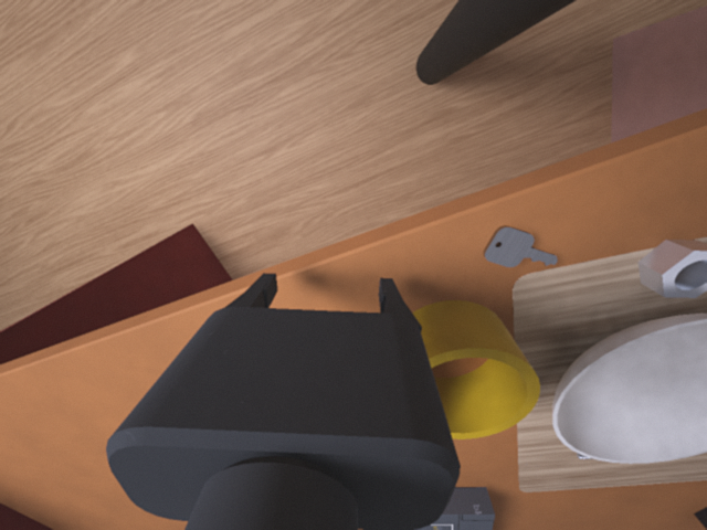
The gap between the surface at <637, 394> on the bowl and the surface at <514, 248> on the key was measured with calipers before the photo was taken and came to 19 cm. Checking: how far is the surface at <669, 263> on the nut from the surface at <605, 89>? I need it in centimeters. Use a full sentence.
The segment joining the surface at <669, 263> on the nut and the surface at <605, 89> has a length of 91 cm.
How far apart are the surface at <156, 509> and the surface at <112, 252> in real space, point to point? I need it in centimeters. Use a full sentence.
As the crow flies, the surface at <156, 509> to the surface at <112, 252> is 135 cm.
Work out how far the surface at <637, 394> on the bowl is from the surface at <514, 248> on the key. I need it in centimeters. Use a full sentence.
The direct distance between the surface at <637, 394> on the bowl and the surface at <514, 248> on the key works out to 19 cm.
